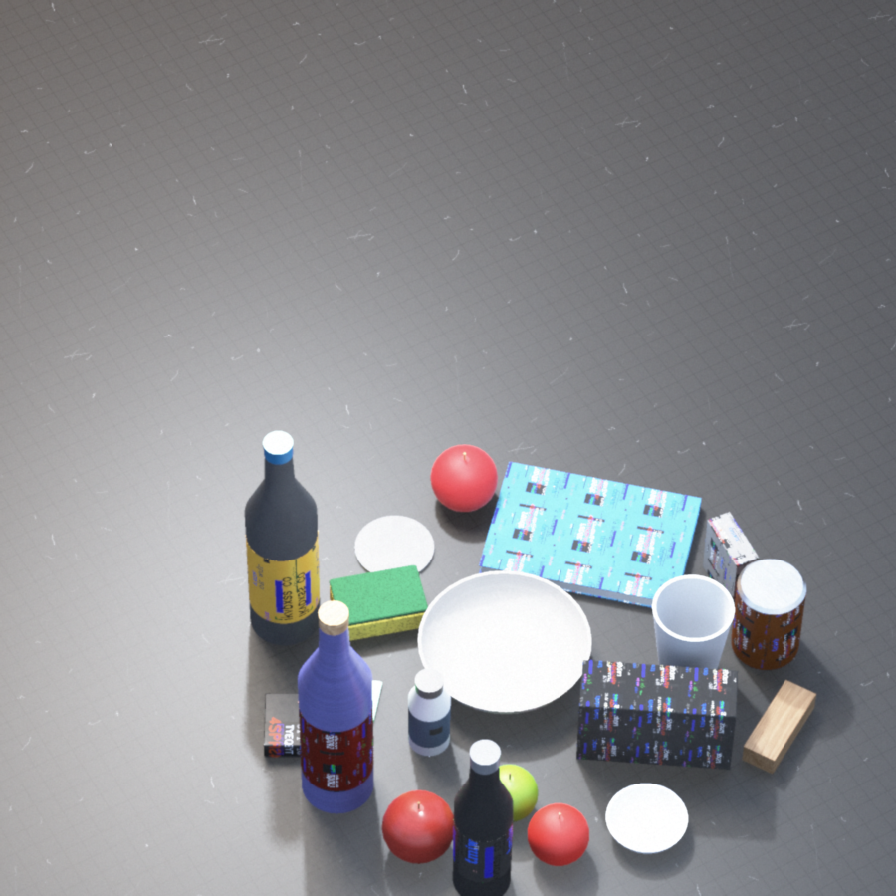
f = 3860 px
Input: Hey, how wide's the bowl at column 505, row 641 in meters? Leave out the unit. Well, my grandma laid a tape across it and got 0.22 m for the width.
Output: 0.22
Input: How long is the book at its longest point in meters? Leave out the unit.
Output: 0.26
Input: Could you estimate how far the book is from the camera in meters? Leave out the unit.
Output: 5.07
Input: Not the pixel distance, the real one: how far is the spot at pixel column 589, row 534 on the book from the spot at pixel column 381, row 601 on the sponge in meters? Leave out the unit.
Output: 0.3
